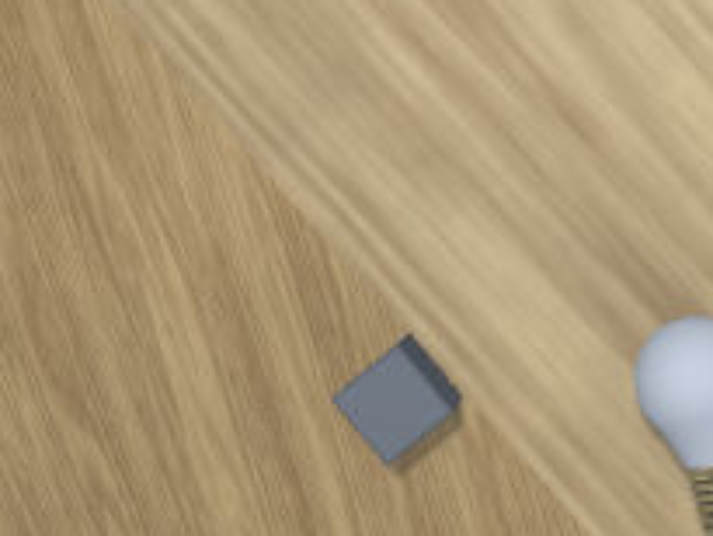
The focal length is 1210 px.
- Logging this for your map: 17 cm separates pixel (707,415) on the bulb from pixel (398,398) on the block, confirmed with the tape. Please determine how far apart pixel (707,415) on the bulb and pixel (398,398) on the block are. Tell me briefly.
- 17 cm, as you mentioned.
